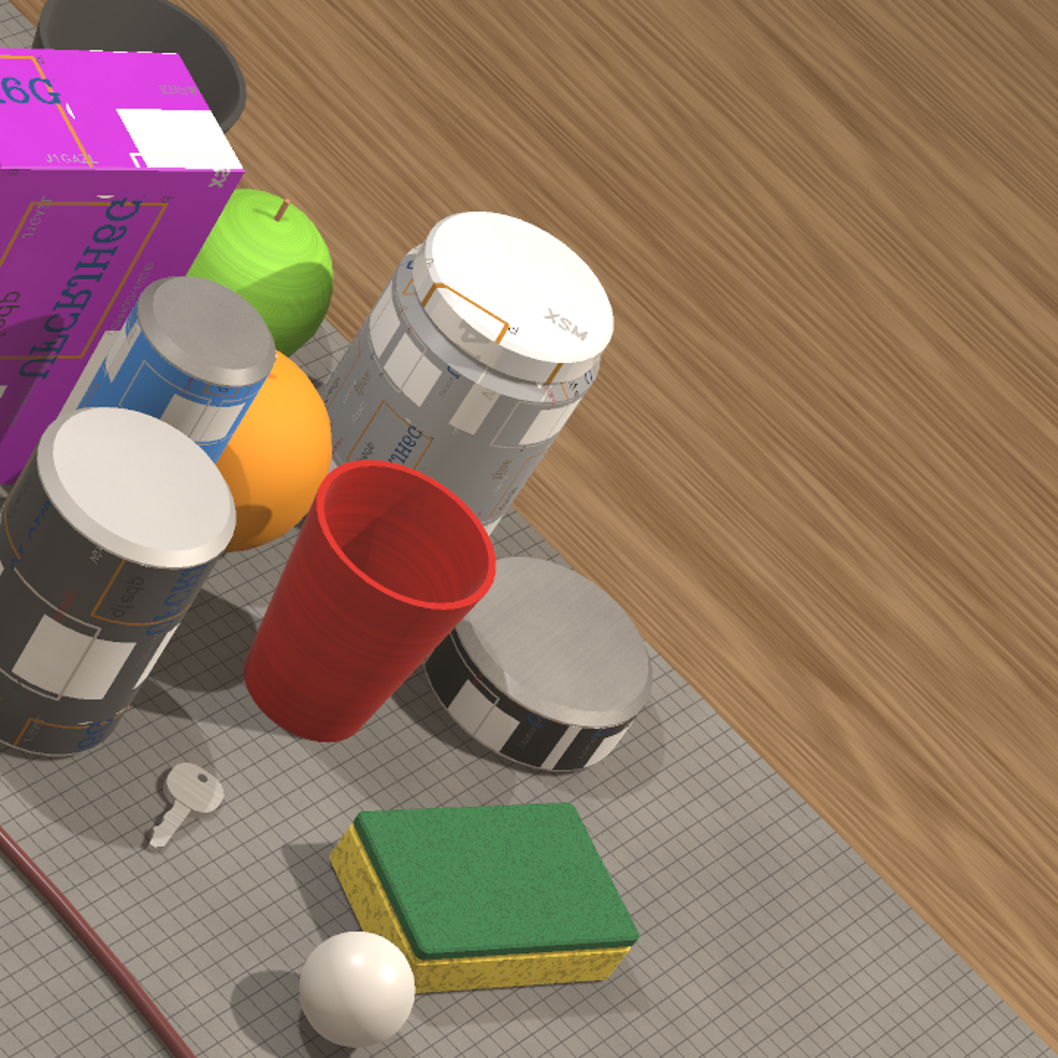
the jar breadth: 0.09 m.
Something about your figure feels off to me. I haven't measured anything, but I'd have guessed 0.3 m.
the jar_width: 0.09 m.
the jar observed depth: 1.6 m.
